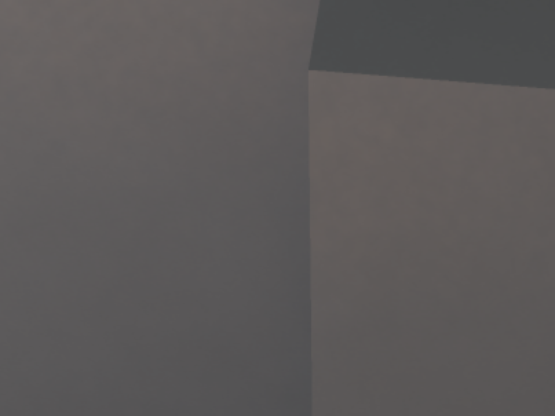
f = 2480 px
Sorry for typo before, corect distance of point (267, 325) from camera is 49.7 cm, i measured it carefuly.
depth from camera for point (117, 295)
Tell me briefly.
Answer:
Point (117, 295) is at a depth of 49.6 cm.
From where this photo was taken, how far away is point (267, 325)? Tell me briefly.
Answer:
The camera depth at point (267, 325) is 49.7 cm.
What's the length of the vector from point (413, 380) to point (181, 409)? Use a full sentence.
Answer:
Taking depth into account, point (413, 380) and point (181, 409) are 8.2 cm apart.
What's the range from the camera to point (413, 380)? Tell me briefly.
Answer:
The camera sees point (413, 380) at a depth of 45.3 cm.
